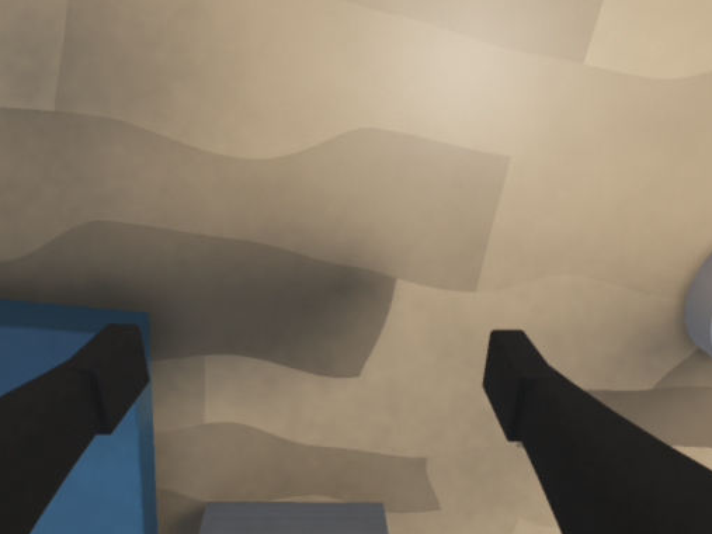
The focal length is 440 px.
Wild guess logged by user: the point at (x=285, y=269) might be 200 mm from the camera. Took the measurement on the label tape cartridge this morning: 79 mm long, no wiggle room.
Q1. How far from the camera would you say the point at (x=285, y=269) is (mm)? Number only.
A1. 203

